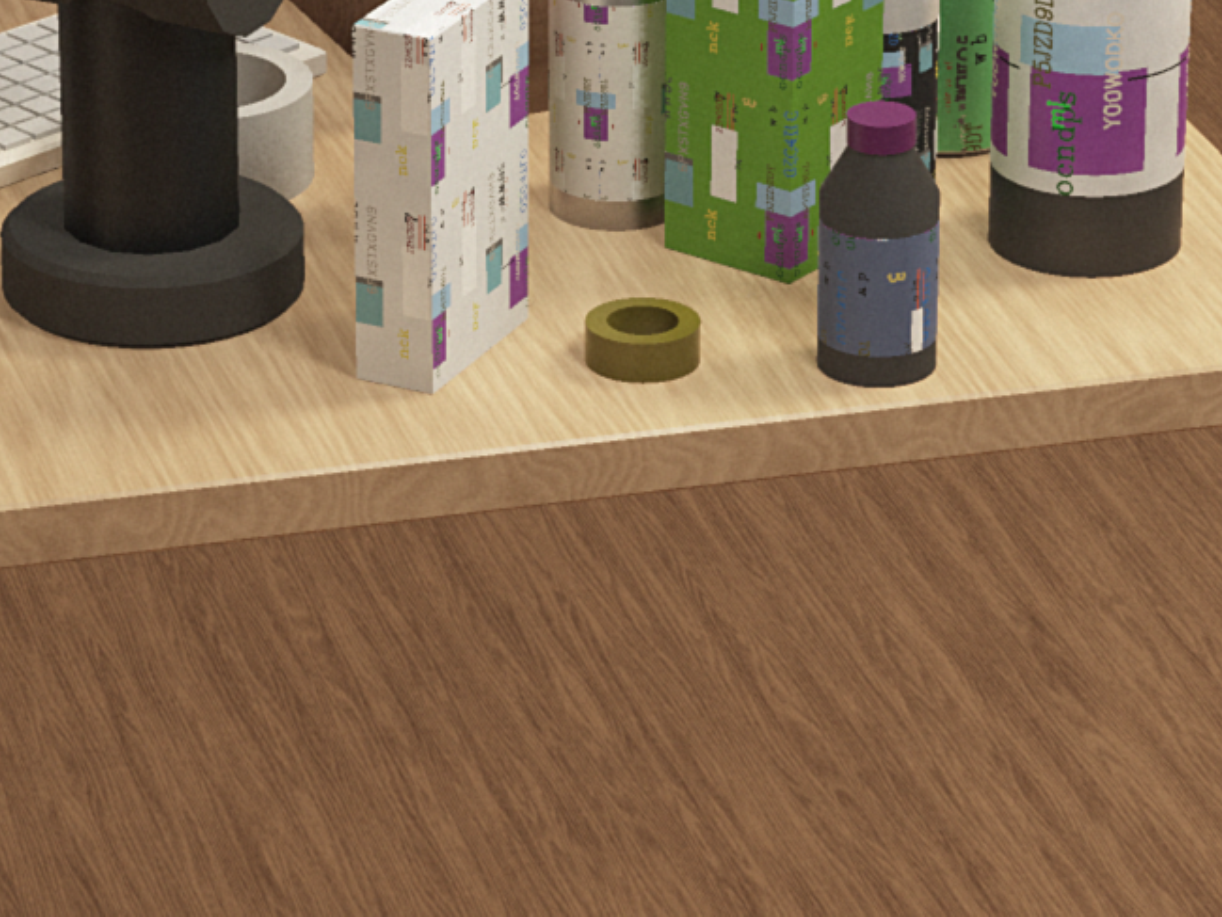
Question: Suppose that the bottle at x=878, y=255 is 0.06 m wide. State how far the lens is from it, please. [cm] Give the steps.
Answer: Actual span = 6.0 cm (as stated)
Edges: (820, 244), (938, 244)
Apparent span = 938 - 820 = 118 px
Focal length ~ 6840 px
Distance = focal length * actual span / apparent span = 6840 * 6.0 / 118 = 347.8 cm
